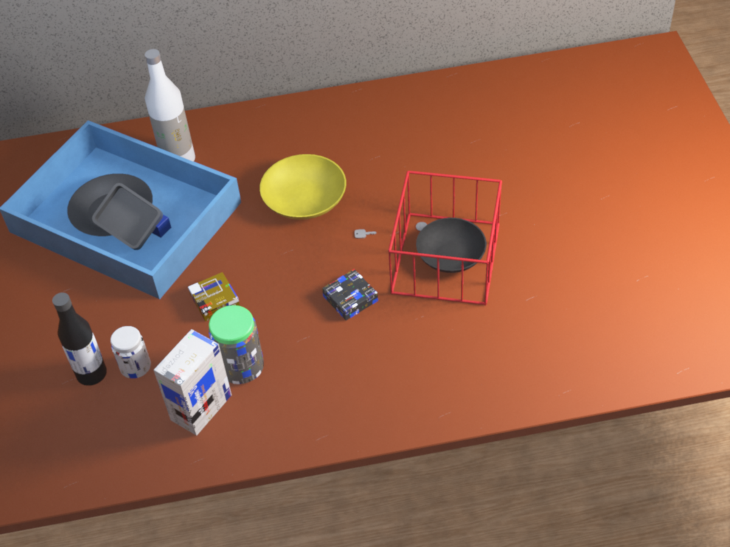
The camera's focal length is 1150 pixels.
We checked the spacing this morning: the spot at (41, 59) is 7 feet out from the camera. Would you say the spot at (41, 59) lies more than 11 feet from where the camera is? No.
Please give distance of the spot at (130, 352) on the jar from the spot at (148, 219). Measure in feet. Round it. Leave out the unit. 1
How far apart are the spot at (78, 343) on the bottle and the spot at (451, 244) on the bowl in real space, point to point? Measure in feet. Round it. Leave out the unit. 2
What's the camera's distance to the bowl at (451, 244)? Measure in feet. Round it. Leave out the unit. 6
